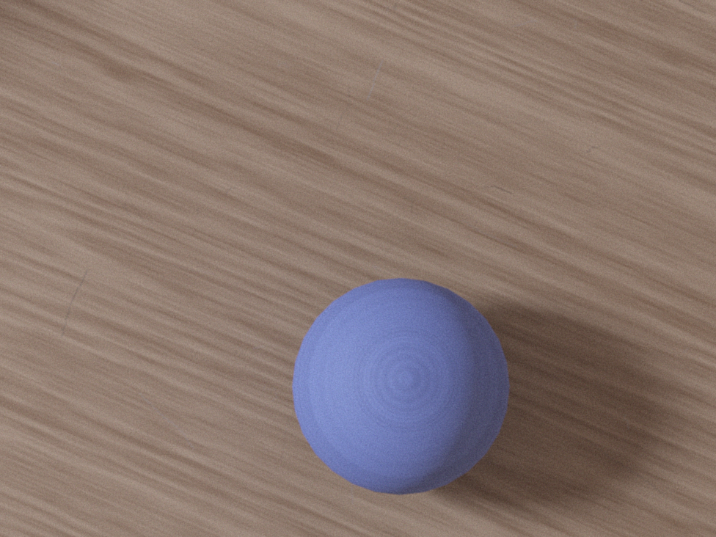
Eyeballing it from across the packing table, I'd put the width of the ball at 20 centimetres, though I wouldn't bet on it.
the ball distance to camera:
74 centimetres
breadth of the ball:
4.8 centimetres
